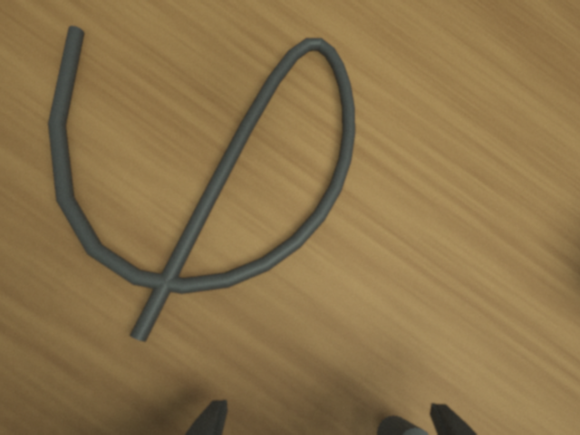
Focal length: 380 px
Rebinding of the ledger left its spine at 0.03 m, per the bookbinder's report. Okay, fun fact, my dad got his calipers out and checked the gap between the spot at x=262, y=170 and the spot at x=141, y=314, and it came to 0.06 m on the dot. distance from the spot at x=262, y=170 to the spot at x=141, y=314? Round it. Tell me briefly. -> 0.06 m
